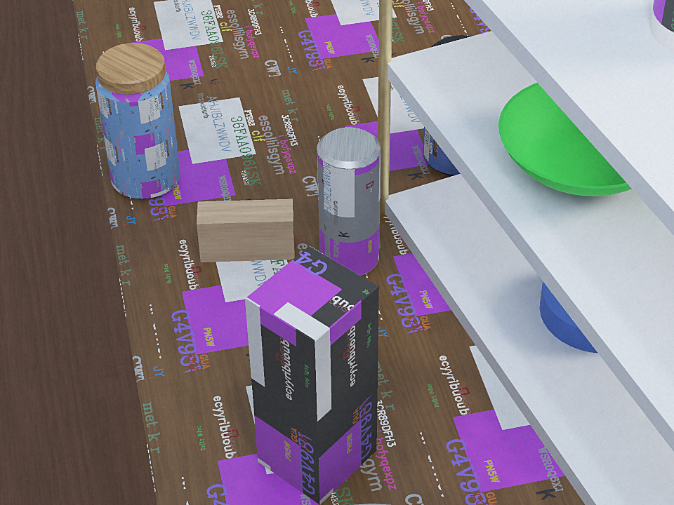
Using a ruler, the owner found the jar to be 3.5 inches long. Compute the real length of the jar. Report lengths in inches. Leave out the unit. 3.5
